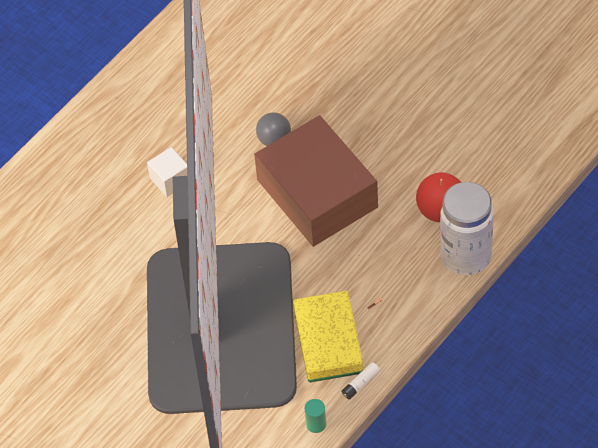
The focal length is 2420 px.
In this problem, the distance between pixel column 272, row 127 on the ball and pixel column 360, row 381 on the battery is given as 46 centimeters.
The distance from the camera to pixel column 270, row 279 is 371 centimeters.
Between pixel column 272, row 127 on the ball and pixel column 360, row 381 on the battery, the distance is 46 centimeters.
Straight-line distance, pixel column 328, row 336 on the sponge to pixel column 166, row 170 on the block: 39 centimeters.
